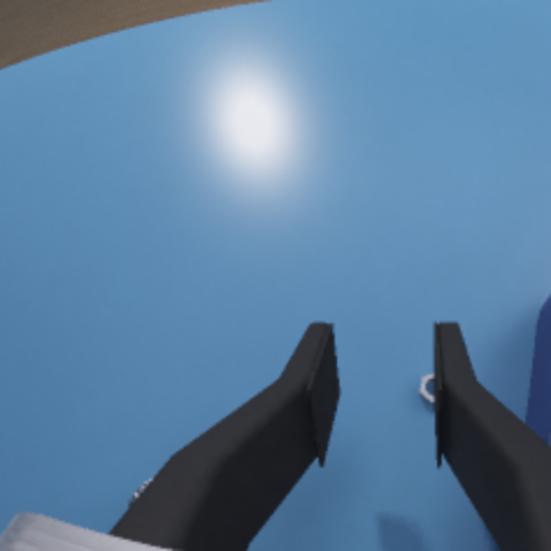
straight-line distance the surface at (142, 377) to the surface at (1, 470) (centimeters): 8.8
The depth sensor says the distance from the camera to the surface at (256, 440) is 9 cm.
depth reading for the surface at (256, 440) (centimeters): 9
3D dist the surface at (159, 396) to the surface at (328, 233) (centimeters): 9.5
